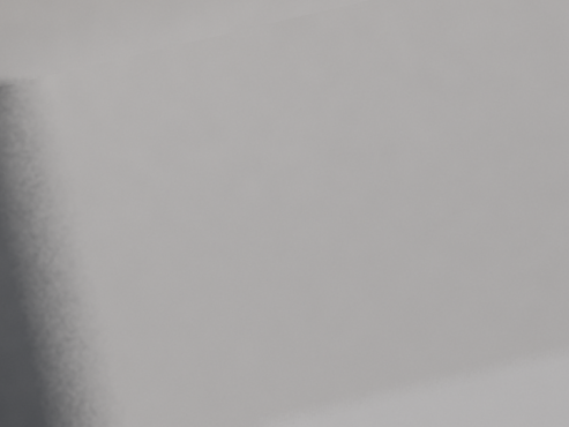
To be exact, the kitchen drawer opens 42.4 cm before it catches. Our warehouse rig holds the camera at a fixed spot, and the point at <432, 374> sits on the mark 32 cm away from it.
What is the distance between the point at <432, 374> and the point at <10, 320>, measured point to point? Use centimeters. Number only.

7.5

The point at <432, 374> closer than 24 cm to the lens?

No.

